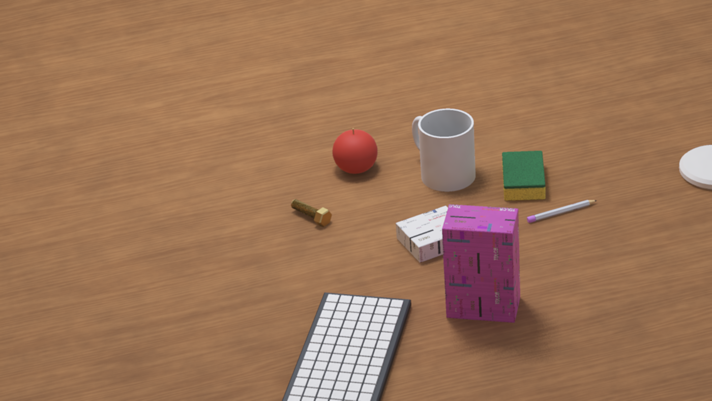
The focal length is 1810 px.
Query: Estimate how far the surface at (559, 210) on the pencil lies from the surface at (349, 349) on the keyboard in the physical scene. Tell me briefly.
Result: Around 1.5 feet, point to point.
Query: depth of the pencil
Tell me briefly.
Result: 9.1 feet.
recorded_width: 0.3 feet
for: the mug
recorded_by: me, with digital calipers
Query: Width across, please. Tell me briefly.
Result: Using the given value, 0.3 feet.
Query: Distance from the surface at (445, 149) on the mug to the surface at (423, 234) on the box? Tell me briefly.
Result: 0.6 feet
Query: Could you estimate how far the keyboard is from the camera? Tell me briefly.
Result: That's 8.9 feet.
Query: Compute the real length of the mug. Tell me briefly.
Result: 0.5 feet end to end.
